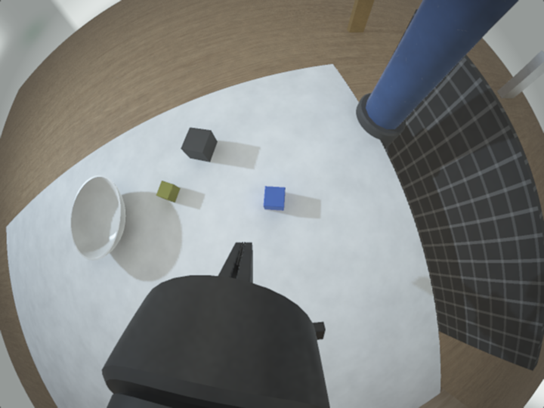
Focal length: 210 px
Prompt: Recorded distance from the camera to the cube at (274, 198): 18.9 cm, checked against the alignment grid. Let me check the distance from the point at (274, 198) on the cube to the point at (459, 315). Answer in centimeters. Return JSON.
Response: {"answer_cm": 41}

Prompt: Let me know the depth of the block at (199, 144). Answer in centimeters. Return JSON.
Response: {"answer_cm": 19.5}

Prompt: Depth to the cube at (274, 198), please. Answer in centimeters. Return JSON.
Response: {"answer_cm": 18.9}

